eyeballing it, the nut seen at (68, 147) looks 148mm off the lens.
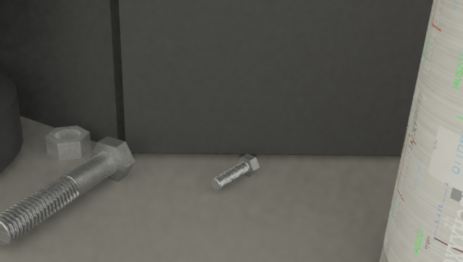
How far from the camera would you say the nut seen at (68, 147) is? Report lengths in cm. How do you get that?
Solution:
Physical size ≈ 2.2 cm
Endpoints: (46, 145), (90, 141)
Size in pixels = √((90 - 46)² + (145 - 141)²) = 44 px
Focal length ≈ 530 px
Depth = focal length · physical size / size in pixels = 530 · 2.2 / 44 = 26.5 cm
